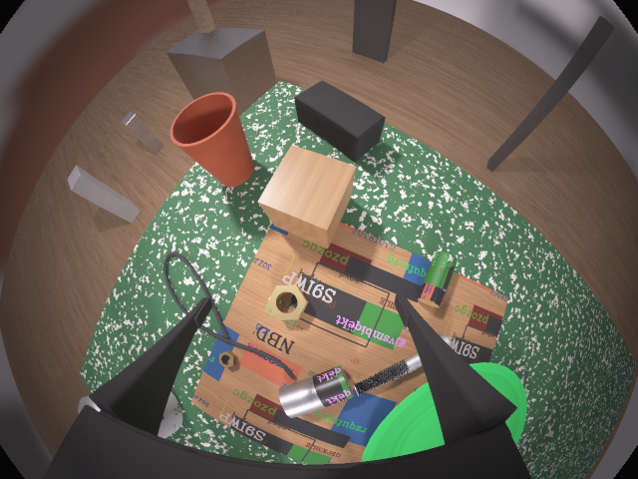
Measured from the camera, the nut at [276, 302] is 212 millimetres away.
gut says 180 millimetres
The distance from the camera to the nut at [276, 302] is 212 millimetres.
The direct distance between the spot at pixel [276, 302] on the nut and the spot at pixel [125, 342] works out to 231 millimetres.
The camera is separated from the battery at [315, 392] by 171 millimetres.
